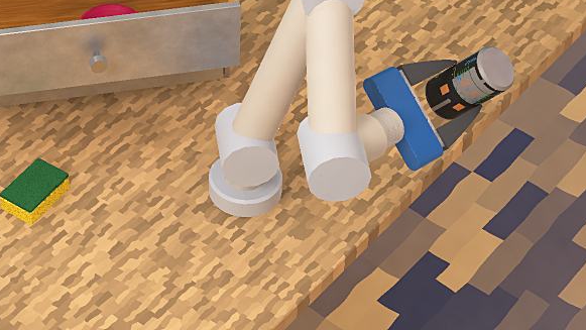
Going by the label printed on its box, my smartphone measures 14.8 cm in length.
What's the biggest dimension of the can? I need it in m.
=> My estimate is 0.13 m.
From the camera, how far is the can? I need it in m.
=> It's roughly 2.1 m from the lens.
